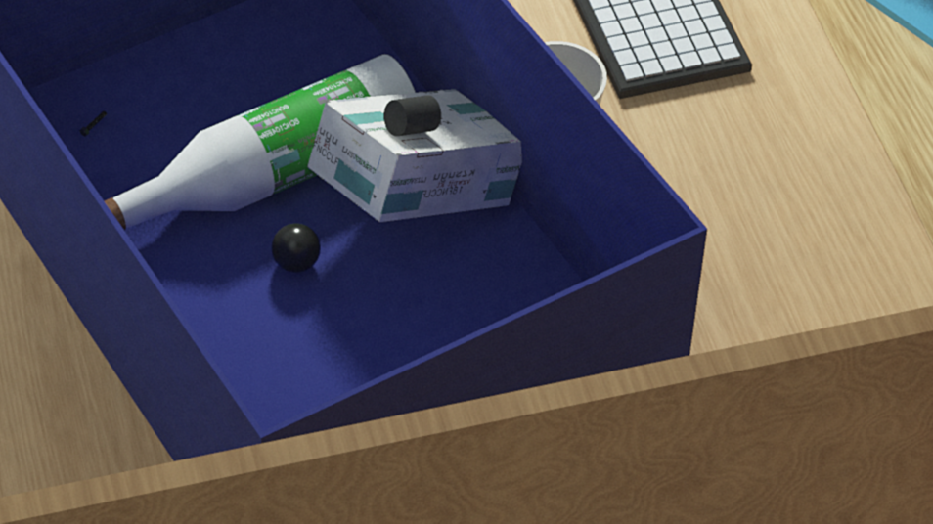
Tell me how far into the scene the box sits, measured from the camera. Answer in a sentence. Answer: That's 2.41 m.
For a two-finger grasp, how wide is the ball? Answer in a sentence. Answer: I'd say 0.04 m.
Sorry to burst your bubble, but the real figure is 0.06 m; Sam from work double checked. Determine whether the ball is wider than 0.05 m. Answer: Yep.
